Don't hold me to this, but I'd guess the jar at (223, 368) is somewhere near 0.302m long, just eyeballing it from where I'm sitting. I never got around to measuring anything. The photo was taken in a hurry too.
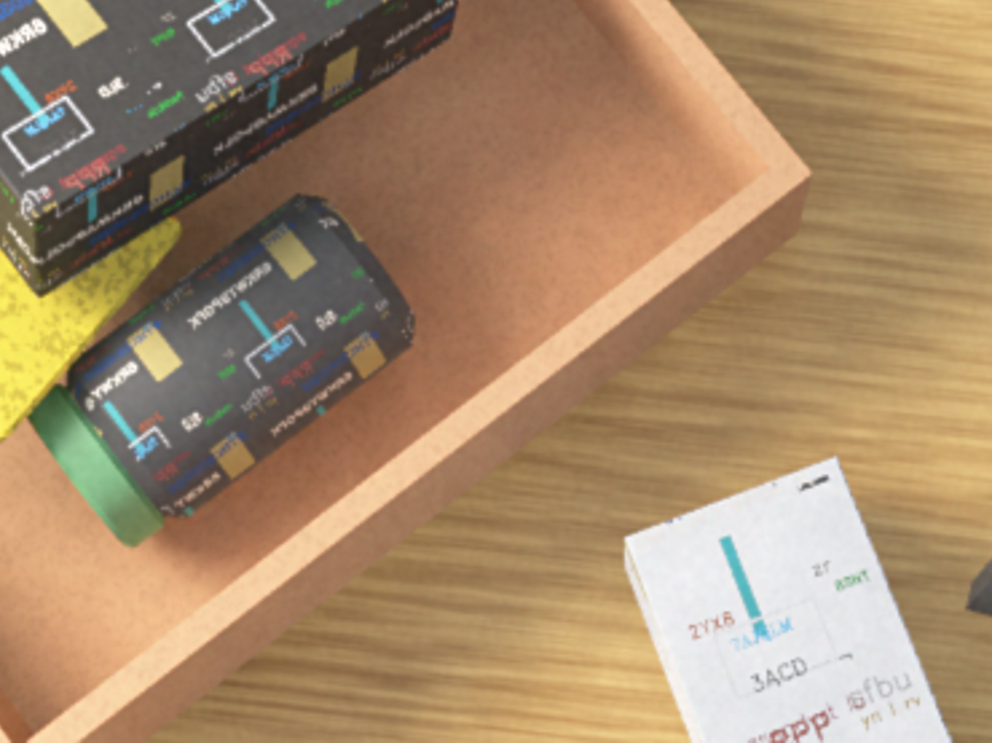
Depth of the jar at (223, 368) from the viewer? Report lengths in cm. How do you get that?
Physical size ≈ 11.3 cm
Edge pixels: (72, 483), (371, 255)
Size in the image = sqrt((371 - 72)^2 + (483 - 255)^2) = 376 px
Focal length ≈ 3030 px
Depth = focal length * physical size / size in the image = 3030 * 11.3 / 376 = 91.1 cm
